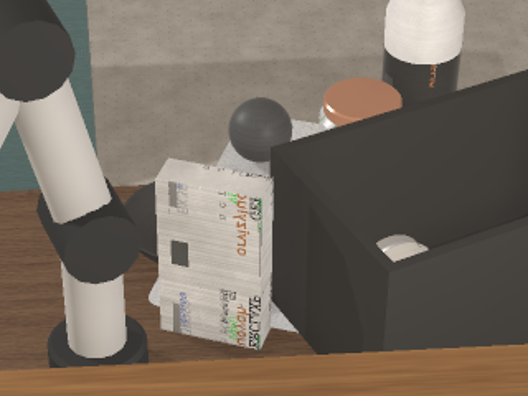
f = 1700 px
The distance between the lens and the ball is 1.73 m.
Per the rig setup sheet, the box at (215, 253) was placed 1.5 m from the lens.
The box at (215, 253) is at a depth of 1.5 m.
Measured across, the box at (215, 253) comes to 0.1 m.
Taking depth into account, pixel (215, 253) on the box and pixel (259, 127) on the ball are 0.28 m apart.
